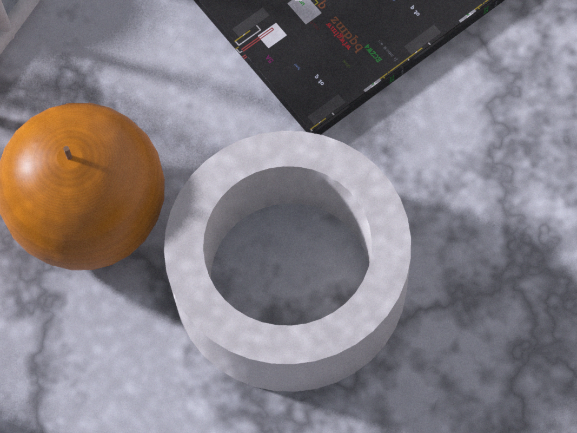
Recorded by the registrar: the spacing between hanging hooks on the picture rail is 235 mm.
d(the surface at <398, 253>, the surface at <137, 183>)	121 mm.
